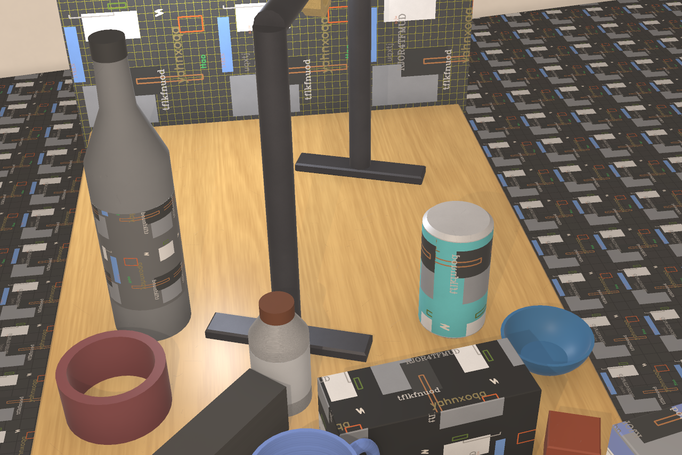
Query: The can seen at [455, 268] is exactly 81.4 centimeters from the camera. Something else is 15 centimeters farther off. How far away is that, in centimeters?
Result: 96.4 centimeters
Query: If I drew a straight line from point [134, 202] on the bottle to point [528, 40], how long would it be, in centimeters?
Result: 301.8 centimeters
